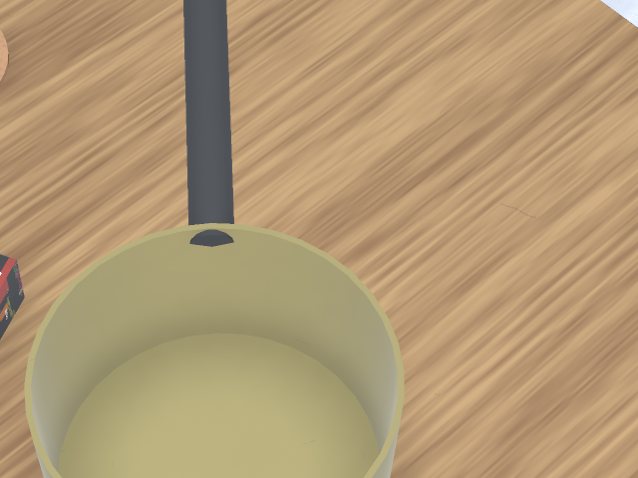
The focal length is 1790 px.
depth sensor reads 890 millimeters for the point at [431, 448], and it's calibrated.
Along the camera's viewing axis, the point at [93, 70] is 1023 millimeters out.
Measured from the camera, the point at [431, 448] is 890 millimeters away.
